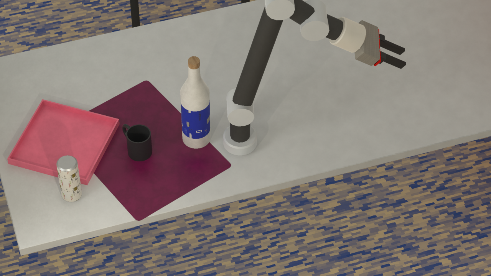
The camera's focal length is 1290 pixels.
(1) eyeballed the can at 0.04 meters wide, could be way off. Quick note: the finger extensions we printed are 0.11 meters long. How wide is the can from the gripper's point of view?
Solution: 0.05 meters
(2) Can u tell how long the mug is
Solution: 0.1 meters
